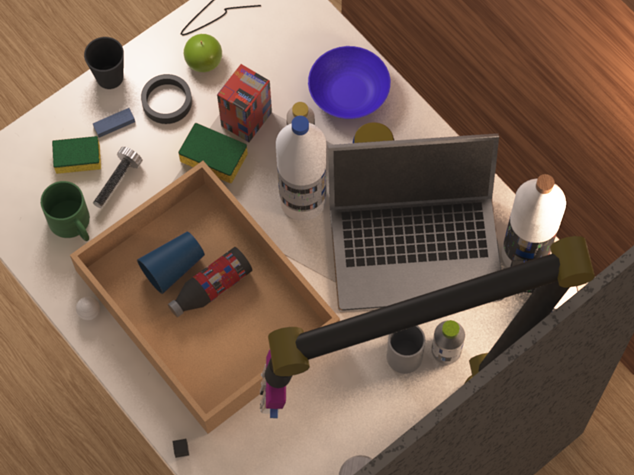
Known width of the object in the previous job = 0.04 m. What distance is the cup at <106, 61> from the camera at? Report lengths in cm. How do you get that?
Actual size ≈ 7.3 cm
Opposite edges: (86, 62), (123, 62)
Size in pixels = 123 − 86 = 37 px
Focal length ≈ 1620 px
Depth = focal length × actual size ÷ size in pixels = 1620 × 7.3 ÷ 37 = 319.6 cm
